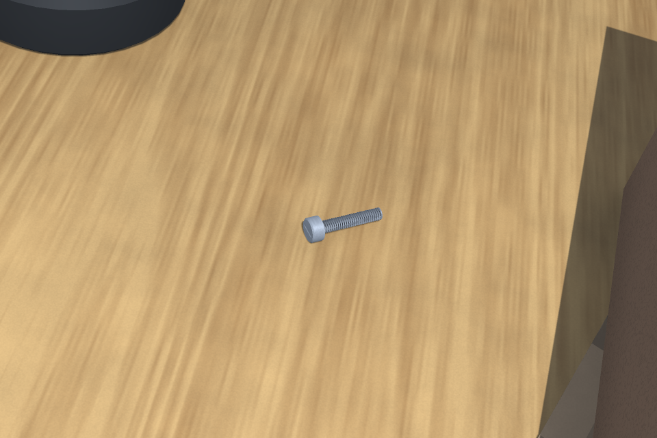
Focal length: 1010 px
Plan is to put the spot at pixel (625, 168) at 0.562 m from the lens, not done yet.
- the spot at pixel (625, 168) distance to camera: 0.521 m
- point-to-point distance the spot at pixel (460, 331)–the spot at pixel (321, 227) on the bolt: 0.075 m
